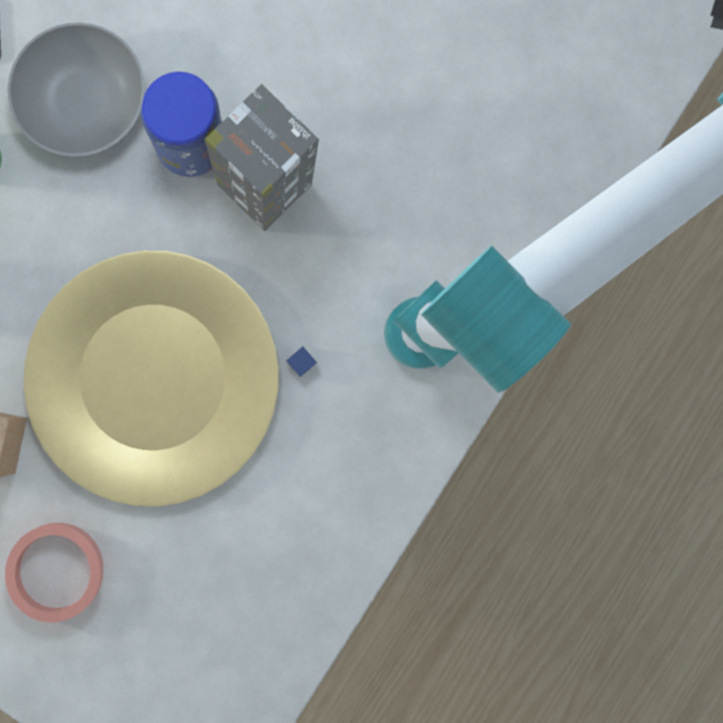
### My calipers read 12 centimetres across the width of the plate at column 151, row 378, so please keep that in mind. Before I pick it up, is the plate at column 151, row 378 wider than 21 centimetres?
No

